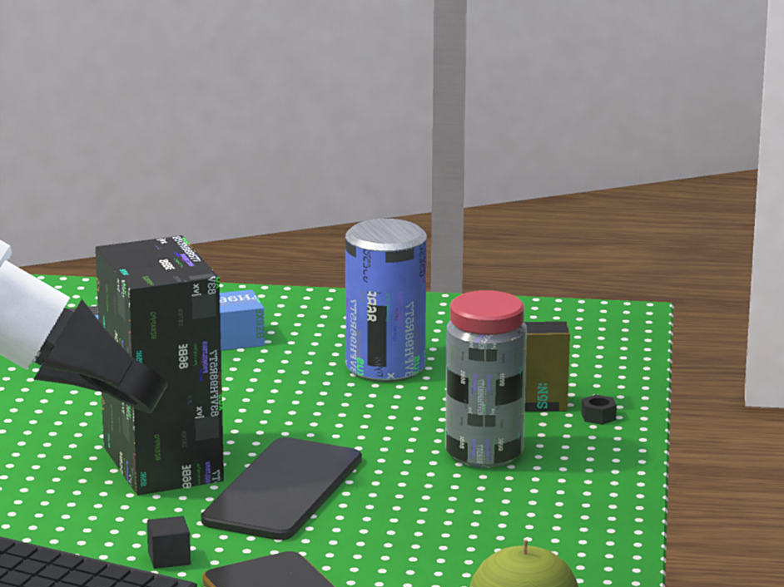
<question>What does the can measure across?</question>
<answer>around 0.2 ft</answer>
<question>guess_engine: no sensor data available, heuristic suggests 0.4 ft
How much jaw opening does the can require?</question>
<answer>around 0.2 ft</answer>
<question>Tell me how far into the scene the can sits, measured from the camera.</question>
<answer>around 7.4 ft</answer>
